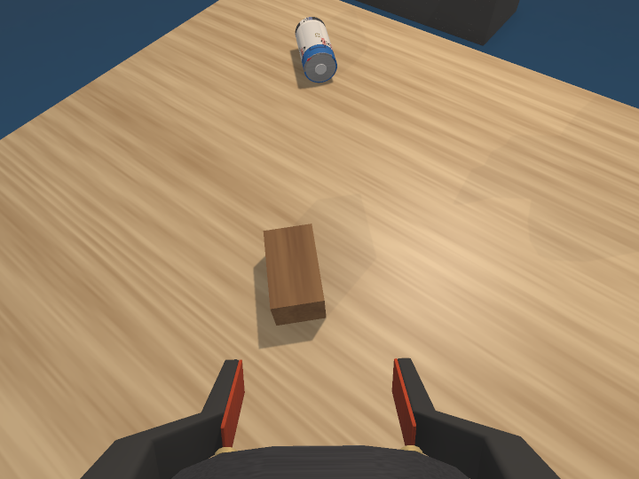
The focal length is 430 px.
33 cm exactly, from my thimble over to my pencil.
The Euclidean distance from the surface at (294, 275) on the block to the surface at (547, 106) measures 23 cm.
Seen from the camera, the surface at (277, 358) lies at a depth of 22 cm.
